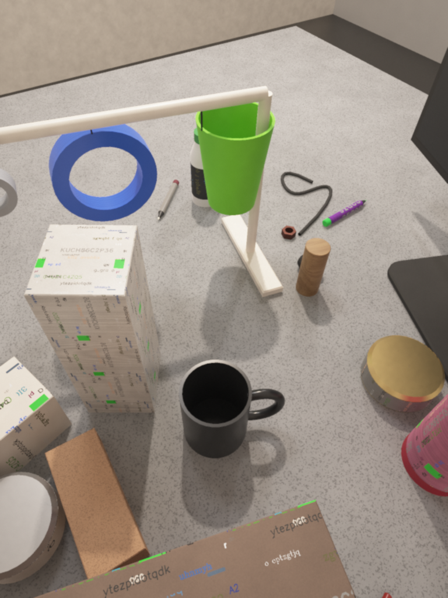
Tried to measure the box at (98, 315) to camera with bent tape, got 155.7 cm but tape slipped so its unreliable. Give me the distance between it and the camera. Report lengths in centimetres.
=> Approximately 32.4 cm.
